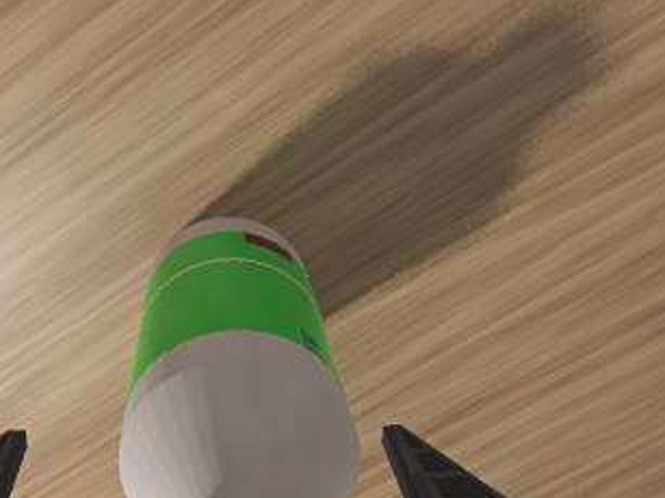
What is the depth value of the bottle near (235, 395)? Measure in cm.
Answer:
18 centimeters
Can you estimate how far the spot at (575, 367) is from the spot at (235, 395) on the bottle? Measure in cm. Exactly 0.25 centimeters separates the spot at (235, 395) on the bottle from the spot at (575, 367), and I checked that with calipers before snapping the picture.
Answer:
Roughly 19 centimeters. The 0.25 centimeters figure must have the wrong number or unit.
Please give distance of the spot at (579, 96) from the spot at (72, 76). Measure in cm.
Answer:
17.7 centimeters
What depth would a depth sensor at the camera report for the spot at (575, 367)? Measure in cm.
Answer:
32.9 centimeters
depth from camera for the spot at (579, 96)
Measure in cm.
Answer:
28.7 centimeters
